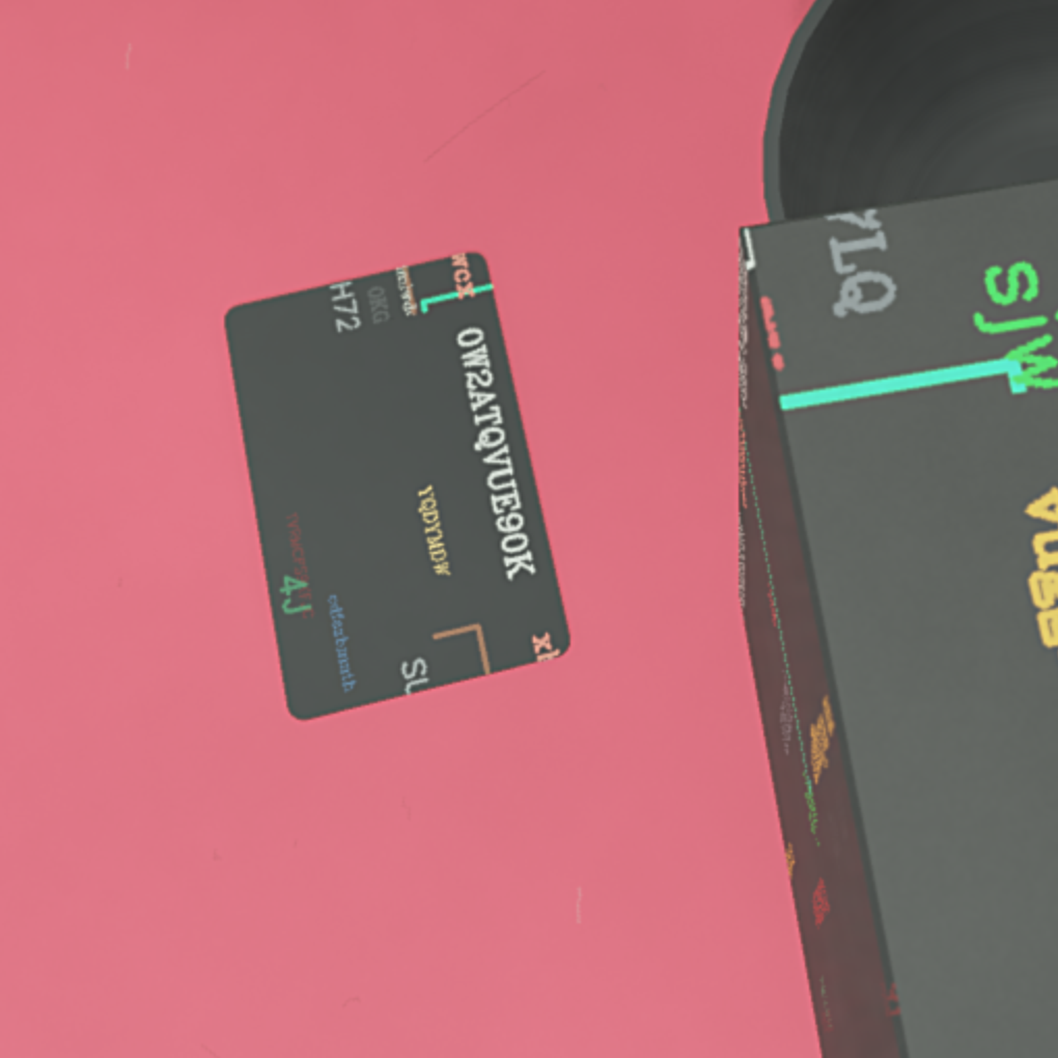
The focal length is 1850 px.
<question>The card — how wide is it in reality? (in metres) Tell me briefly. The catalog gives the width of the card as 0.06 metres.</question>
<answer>0.06 metres</answer>
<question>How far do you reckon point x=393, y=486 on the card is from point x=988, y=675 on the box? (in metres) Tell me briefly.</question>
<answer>0.228 metres</answer>
